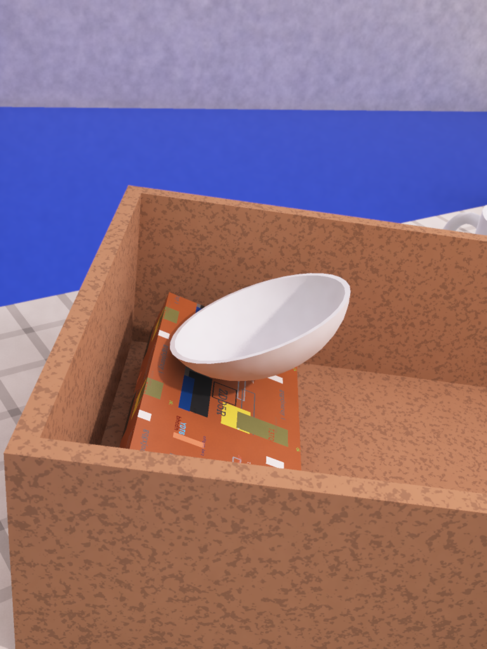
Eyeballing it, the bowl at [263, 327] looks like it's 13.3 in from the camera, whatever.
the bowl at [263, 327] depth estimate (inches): 17.9
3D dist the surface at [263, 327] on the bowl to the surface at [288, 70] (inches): 138.4
